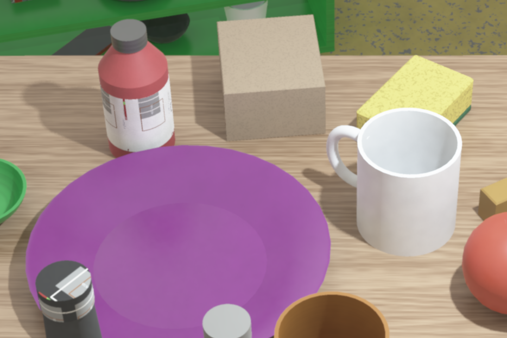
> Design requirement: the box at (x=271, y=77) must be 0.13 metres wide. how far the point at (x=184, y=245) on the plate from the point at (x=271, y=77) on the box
0.18 metres
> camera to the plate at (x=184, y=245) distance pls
1.24 metres
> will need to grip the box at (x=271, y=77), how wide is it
0.09 metres
